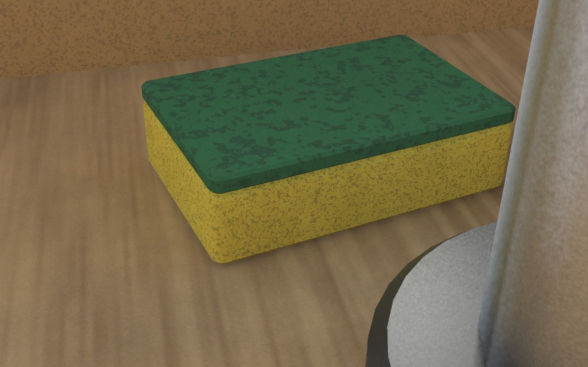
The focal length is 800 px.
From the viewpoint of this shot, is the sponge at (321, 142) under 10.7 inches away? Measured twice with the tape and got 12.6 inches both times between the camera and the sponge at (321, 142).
no

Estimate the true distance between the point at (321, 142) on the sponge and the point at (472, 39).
9.5 inches

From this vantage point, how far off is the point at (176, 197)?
13.8 inches

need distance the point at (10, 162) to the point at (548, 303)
11.2 inches

